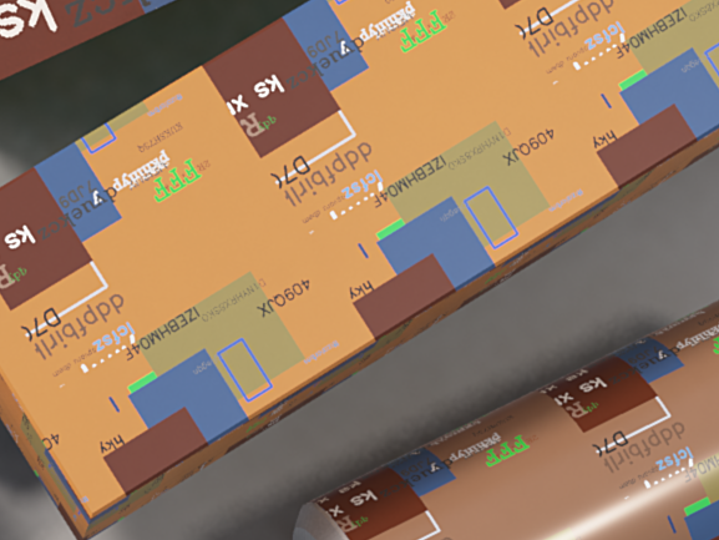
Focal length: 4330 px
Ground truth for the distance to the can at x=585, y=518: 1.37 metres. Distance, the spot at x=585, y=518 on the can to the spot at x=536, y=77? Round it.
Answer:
Approximately 0.14 metres
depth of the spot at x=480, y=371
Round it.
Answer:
Approximately 1.49 metres
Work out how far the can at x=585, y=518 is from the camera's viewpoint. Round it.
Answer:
1.37 metres
